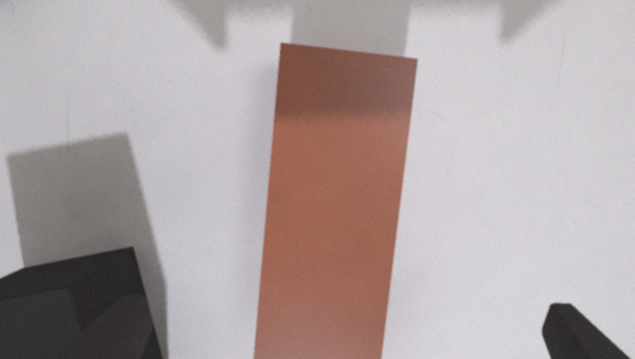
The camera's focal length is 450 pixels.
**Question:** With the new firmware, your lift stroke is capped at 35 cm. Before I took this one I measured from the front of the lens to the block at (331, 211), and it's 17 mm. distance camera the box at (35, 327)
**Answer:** Roughly 16.5 cm.

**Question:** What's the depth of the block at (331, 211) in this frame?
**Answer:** It looks closer to 16.6 cm, so I'd double-check that 17 mm.

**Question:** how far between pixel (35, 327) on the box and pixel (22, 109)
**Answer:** My estimate is 10 cm.

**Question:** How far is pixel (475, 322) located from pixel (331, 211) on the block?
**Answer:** I'd say 10.5 cm.

